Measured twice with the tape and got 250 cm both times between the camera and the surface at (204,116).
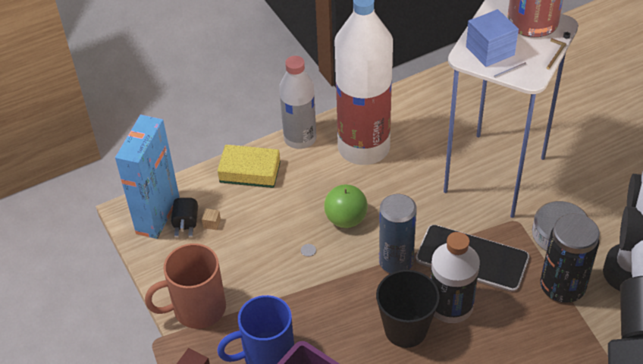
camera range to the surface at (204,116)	250 cm
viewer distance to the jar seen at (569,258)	130 cm
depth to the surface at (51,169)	236 cm
